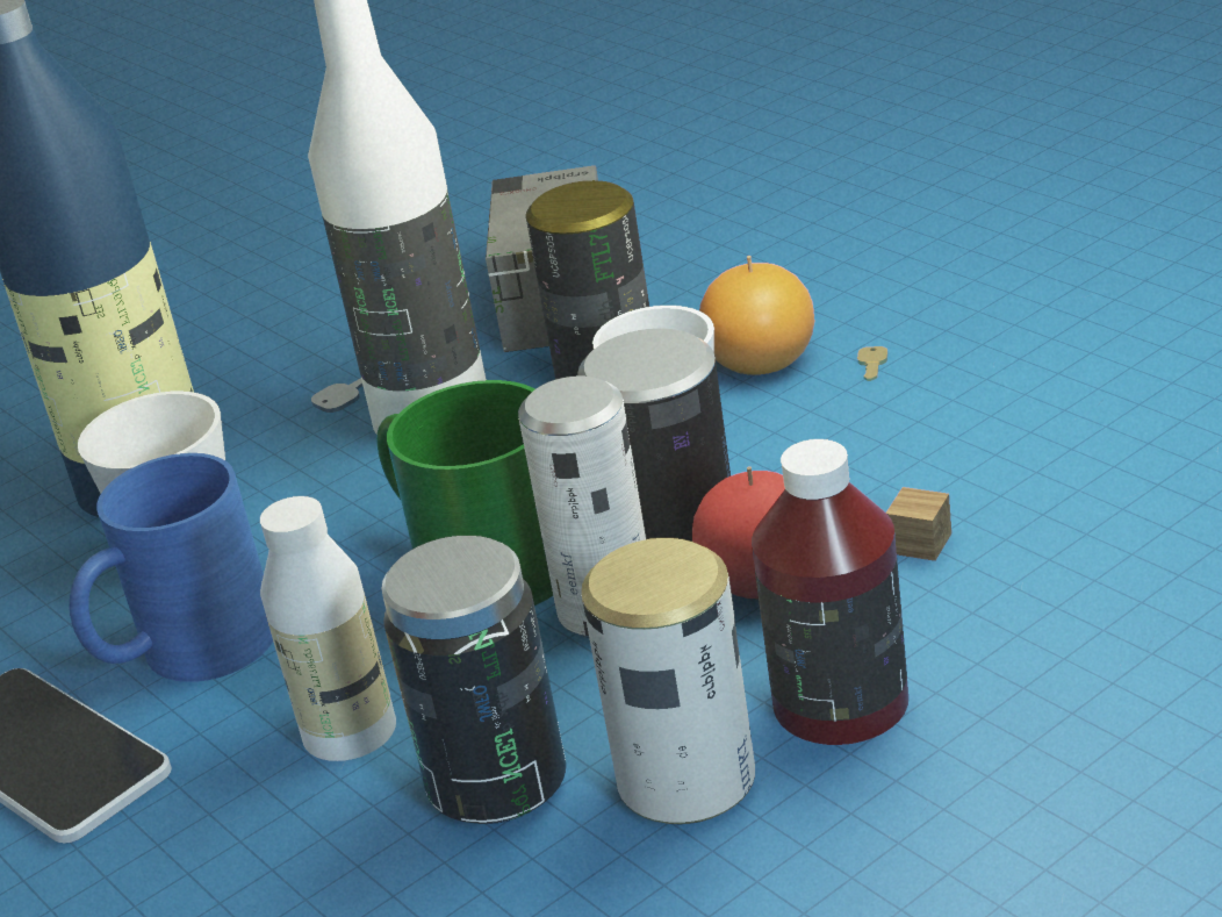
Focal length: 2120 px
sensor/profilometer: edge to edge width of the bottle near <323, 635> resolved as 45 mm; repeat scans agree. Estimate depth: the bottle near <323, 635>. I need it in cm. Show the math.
True size = 4.5 cm (from the question)
Edge pixels: (273, 640), (369, 615)
Apparent size = √((369 - 273)² + (640 - 615)²) = 99 px
Distance = focal length · true size / apparent size = 2120 · 4.5 / 99 = 96.4 cm
